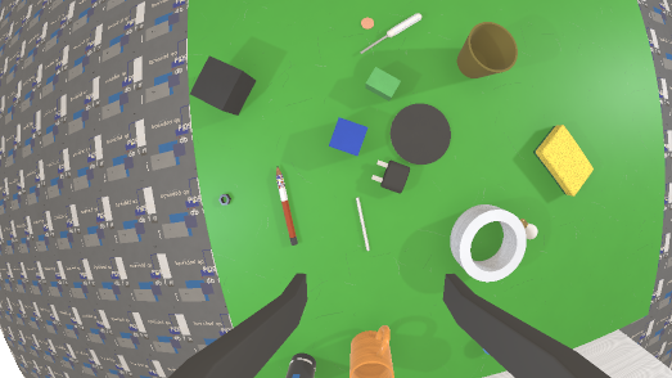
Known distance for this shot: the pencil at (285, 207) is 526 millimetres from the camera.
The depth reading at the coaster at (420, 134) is 503 millimetres.
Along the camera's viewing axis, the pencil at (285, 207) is 526 millimetres out.
